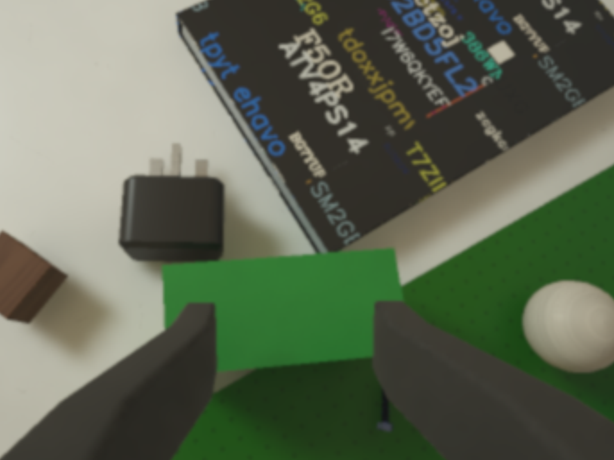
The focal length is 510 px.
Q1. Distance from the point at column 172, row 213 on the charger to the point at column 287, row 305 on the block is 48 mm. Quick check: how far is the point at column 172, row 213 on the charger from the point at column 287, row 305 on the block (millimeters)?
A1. 48 mm

